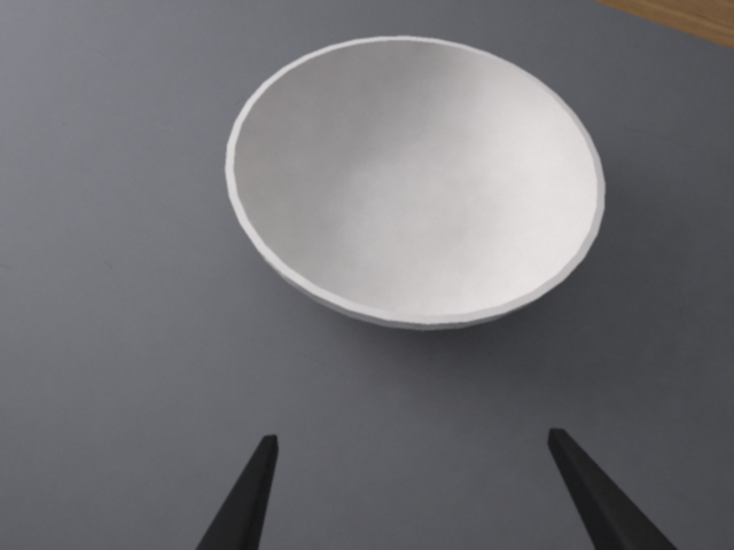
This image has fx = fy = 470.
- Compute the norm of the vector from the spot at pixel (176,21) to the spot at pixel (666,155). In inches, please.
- around 11.7 inches
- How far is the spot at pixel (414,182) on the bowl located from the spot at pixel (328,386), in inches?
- around 4.2 inches
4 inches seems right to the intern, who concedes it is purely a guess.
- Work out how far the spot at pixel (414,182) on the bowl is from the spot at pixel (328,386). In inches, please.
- around 4.2 inches
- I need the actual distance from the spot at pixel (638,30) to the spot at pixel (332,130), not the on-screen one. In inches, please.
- around 9 inches
